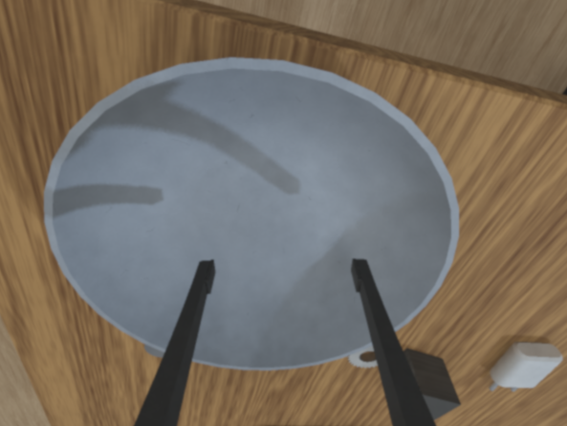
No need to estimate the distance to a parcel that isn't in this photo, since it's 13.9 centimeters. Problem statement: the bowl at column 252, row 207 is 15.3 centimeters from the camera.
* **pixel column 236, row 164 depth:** 14 centimeters
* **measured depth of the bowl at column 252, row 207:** 15.3 centimeters
